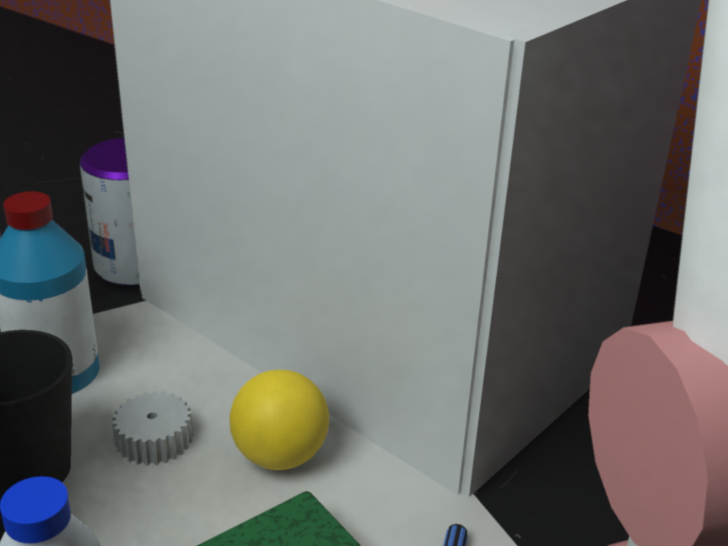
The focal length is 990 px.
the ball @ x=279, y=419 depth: 25 inches
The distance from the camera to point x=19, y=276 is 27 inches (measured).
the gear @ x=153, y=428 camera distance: 27 inches
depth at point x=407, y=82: 22 inches
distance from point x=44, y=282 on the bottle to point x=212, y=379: 6 inches
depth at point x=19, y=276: 27 inches
